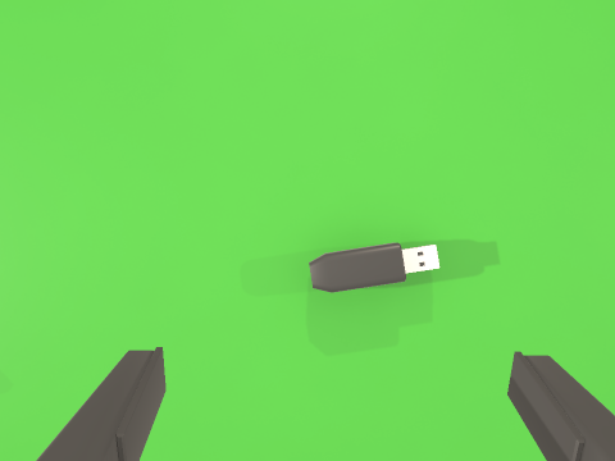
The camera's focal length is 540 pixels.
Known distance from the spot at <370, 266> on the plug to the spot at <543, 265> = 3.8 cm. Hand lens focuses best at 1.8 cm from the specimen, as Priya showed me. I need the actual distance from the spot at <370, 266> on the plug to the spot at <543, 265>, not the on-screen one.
3.8 cm
